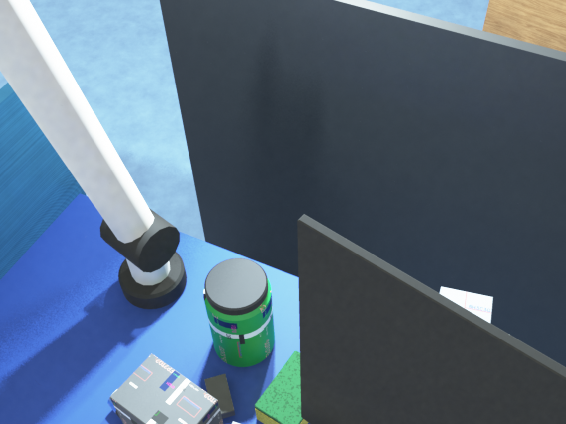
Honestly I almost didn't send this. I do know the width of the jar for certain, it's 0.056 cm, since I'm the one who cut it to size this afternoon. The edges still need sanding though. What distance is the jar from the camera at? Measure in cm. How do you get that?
0.056 cm can't be right, so I'll go by the picture.
True size ≈ 8.0 cm
Edge pixels: (208, 318), (272, 306)
Apparent size = √((272 − 208)² + (318 − 306)²) = 65 px
Focal length ≈ 680 px
Distance = focal length × true size ÷ apparent size = 680 × 8.0 ÷ 65 = 83.7 cm
